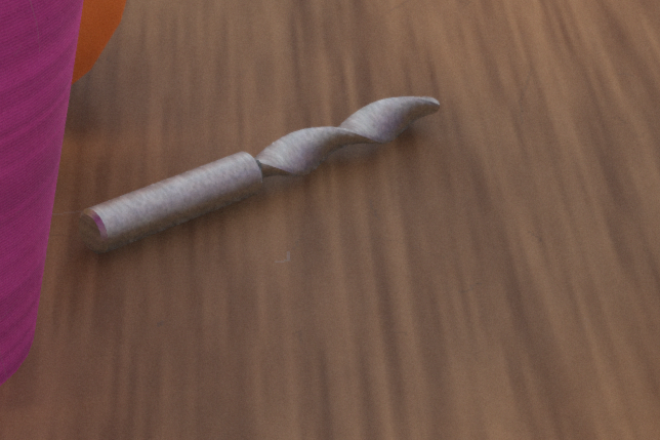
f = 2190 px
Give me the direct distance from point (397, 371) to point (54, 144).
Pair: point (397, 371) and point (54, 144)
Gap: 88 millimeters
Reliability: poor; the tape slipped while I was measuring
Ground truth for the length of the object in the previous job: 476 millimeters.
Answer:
~69 millimeters
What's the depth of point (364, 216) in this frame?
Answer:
~406 millimeters
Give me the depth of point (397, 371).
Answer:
~362 millimeters
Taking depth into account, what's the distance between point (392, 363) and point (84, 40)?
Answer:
~96 millimeters
